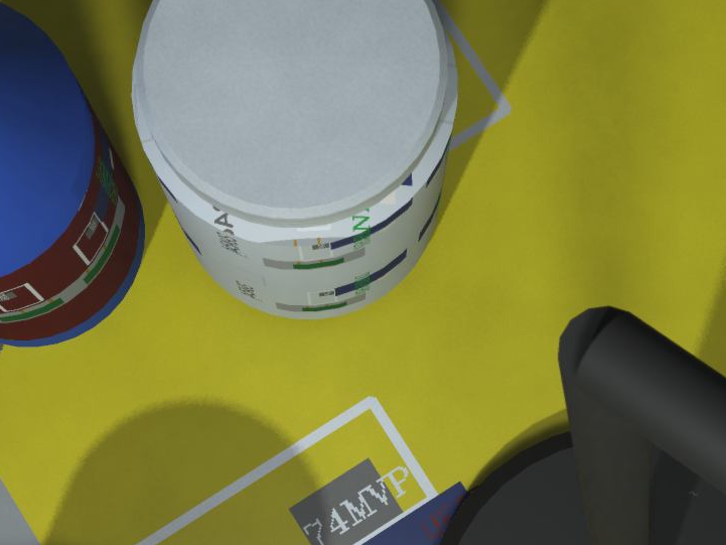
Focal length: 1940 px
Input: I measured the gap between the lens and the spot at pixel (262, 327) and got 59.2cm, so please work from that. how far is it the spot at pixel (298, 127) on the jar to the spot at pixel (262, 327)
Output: 14.8cm
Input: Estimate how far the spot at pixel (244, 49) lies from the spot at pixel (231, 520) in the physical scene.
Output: 17.8cm
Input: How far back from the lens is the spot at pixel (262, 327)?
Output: 59.2cm
